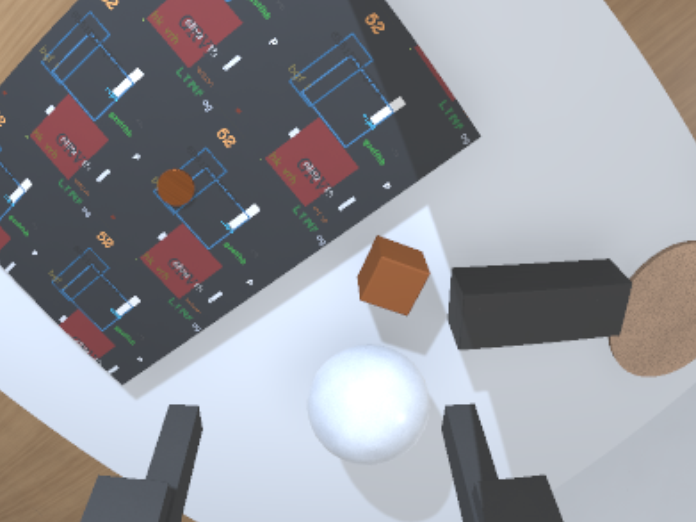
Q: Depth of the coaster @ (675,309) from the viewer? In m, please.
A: 0.321
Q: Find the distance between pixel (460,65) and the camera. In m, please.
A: 0.254
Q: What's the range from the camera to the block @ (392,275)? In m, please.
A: 0.273
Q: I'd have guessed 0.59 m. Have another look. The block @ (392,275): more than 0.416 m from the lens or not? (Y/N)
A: N
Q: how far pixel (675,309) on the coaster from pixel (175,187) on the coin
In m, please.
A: 0.308
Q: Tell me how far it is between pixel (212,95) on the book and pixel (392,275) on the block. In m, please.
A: 0.121
